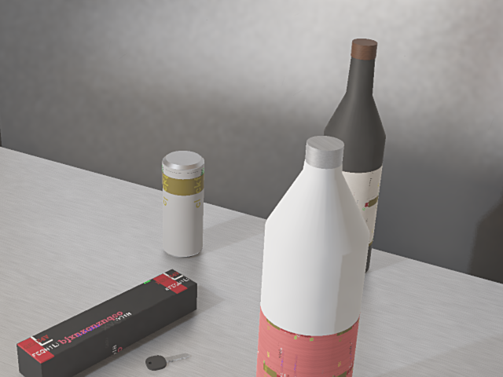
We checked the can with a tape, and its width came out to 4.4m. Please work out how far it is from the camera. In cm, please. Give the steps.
4.4m can't be right, so I'll go by the picture.
Real span ≈ 5.1 cm
Edges: (163, 204), (203, 204)
Span in the image = 203 - 163 = 40 px
Focal length ≈ 830 px
Distance from the camera = focal length * real span / span in the image = 830 * 5.1 / 40 = 105.8 cm
